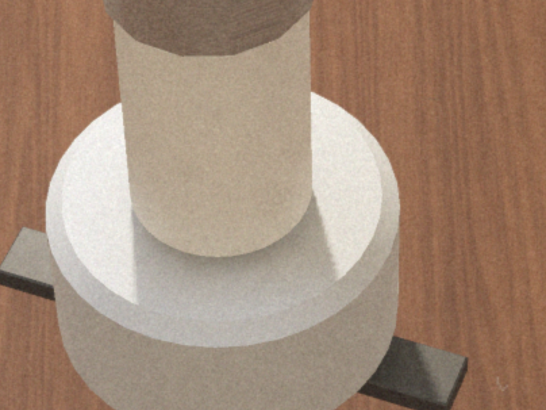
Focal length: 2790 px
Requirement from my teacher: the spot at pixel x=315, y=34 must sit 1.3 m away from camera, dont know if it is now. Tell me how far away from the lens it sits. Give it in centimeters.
100.1 centimeters
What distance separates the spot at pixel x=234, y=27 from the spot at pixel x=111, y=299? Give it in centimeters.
8.3 centimeters
